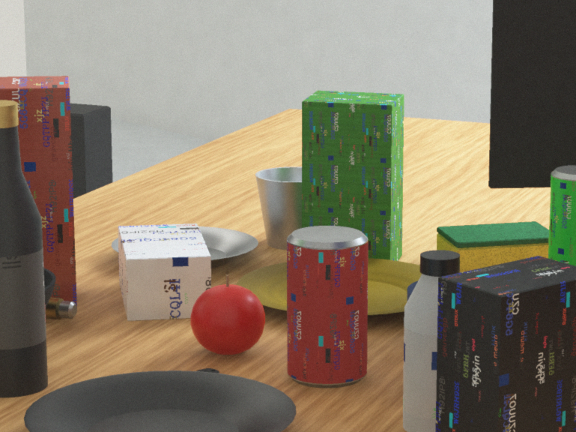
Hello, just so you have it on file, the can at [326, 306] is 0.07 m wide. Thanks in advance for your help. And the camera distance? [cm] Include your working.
Real size = 7.0 cm (as stated)
Endpoints: (287, 307), (367, 307)
Size in pixels = 367 - 287 = 80 px
Focal length ≈ 1850 px
Distance from the camera = focal length * real size / size in pixels = 1850 * 7.0 / 80 = 161.9 cm
